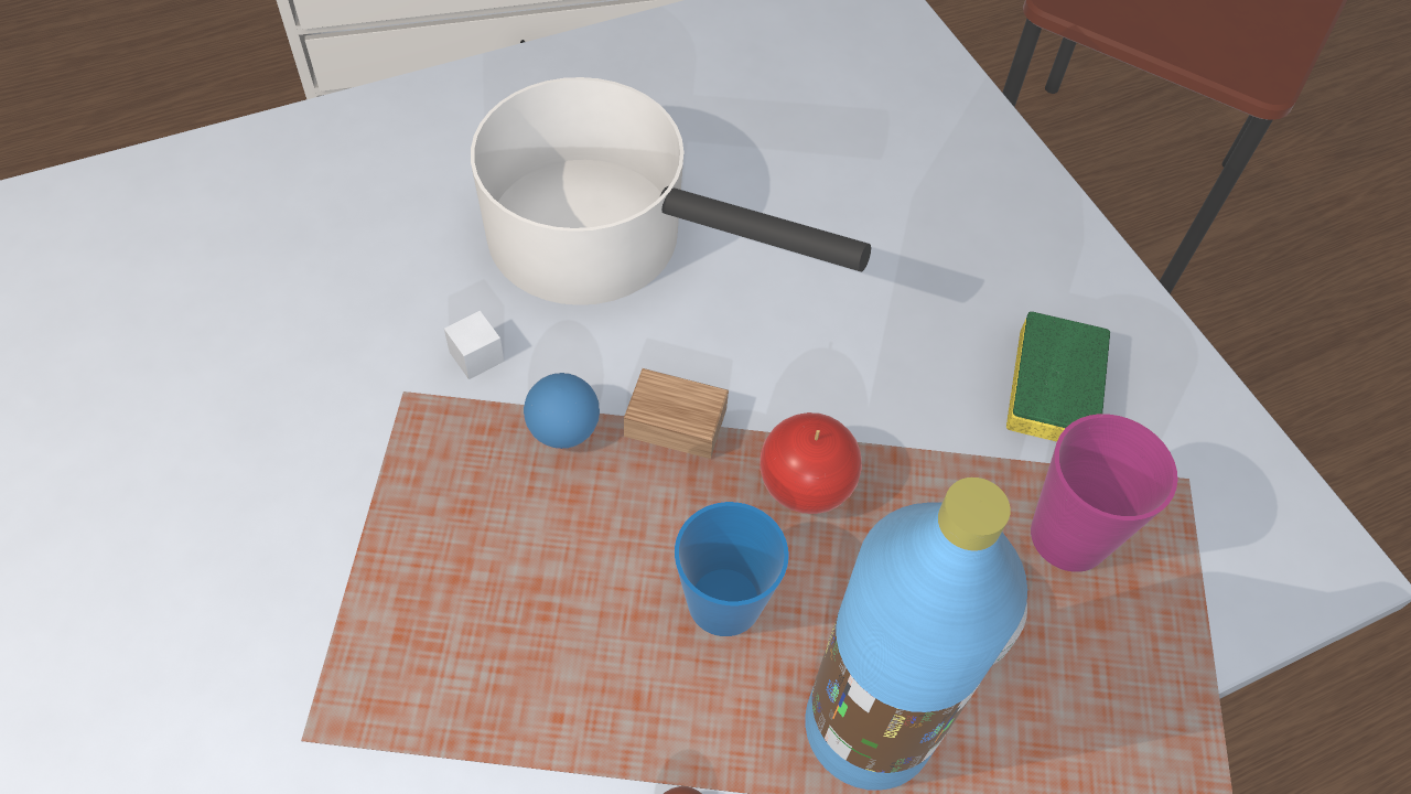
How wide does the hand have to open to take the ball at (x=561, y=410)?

5.5 centimetres.

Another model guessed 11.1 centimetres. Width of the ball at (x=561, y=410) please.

5.5 centimetres.

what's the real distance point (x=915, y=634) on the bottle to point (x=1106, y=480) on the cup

34.6 centimetres.

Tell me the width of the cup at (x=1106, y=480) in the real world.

8.1 centimetres.

